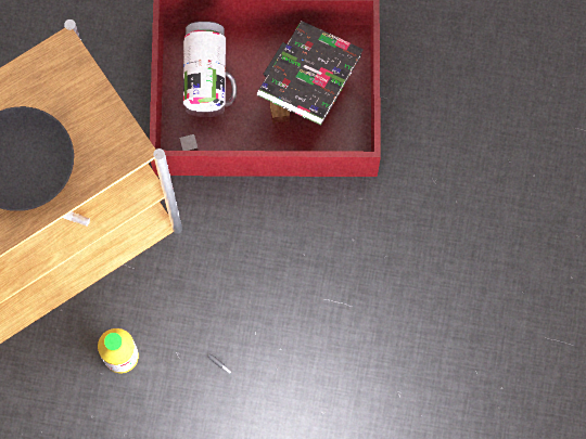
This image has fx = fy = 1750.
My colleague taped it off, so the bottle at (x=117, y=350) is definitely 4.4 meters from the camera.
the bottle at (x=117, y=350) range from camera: 4.4 meters
